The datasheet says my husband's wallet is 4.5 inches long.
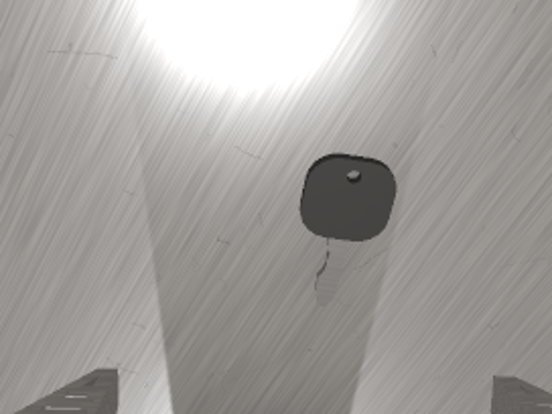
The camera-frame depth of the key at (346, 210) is 7.9 inches.
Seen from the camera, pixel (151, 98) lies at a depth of 7.3 inches.
